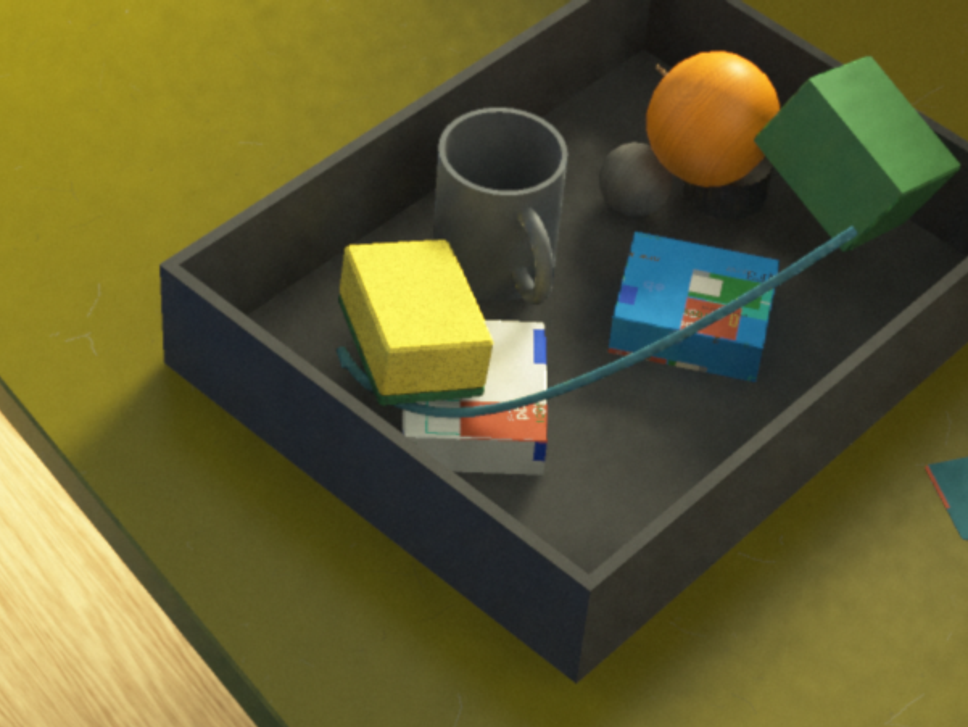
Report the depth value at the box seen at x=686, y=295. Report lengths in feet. 4.6
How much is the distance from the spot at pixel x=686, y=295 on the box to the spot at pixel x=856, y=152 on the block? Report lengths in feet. 0.4
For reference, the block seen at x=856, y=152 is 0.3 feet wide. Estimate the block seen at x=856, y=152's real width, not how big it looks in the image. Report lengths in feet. 0.3
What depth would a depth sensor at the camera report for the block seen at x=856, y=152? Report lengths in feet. 4.9
